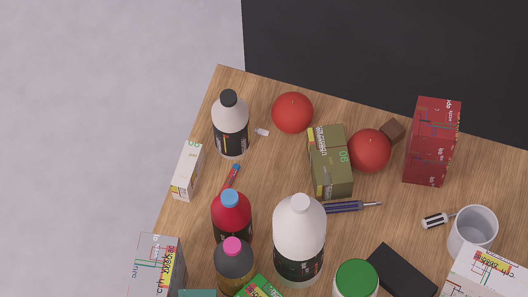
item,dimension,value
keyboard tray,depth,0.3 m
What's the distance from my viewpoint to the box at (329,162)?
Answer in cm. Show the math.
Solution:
Real span ~ 7.2 cm
Opposite edges: (310, 166), (349, 159)
Apparent span = sqrt((349 - 310)**2 + (166 - 159)**2) = 40 px
Focal length ~ 1150 px
Depth = focal length * real span / apparent span = 1150 * 7.2 / 40 = 207.0 cm
